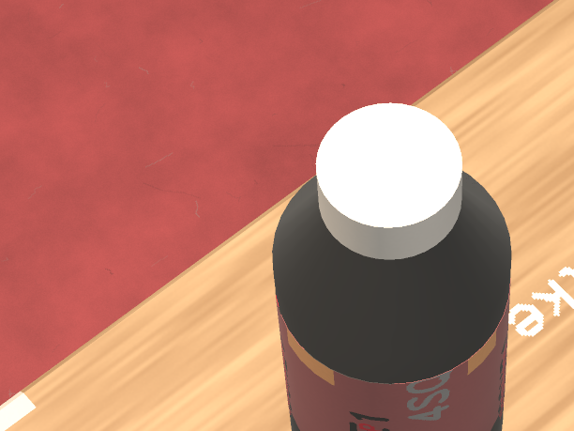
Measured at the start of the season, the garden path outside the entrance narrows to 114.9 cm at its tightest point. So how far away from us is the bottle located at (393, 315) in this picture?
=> 51.7 cm
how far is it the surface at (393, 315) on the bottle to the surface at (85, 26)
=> 109.7 cm
